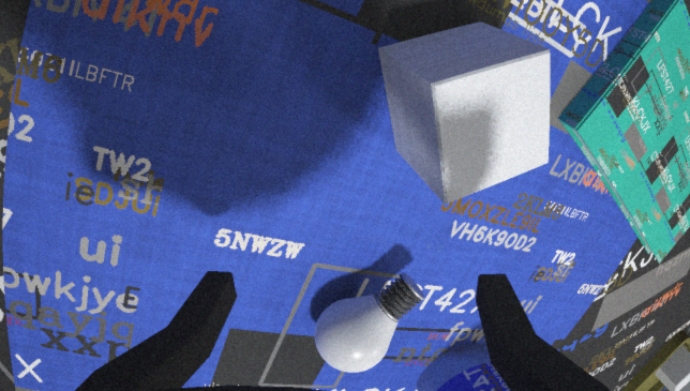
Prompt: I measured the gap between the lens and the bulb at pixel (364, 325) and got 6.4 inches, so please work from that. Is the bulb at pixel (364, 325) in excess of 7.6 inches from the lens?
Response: no

